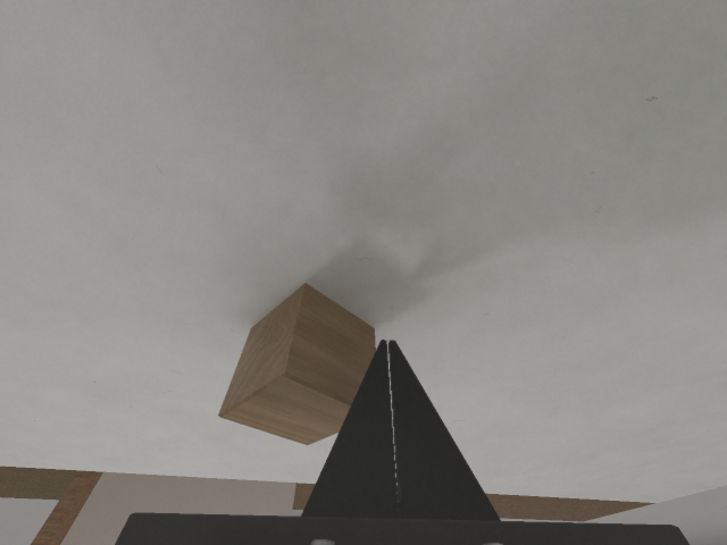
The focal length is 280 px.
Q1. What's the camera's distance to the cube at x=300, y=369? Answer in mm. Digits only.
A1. 95

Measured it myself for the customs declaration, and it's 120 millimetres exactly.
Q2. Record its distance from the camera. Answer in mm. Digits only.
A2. 120

